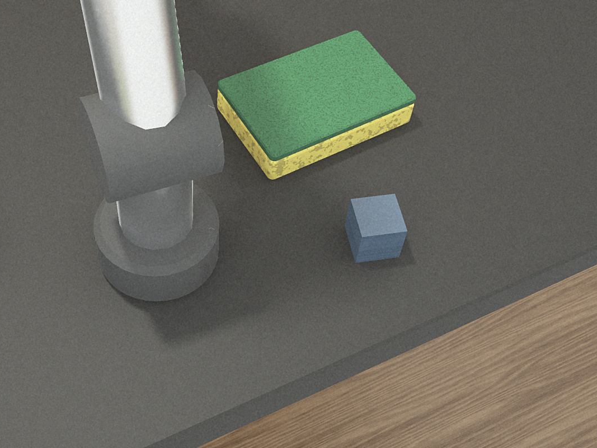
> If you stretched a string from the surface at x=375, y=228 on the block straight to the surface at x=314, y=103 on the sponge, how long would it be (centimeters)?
10.4 cm
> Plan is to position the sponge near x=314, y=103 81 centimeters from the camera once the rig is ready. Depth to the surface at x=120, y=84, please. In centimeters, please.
40.4 cm
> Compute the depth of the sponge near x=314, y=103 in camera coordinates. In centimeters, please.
57.8 cm
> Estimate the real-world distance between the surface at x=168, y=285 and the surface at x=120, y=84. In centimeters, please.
13.4 cm
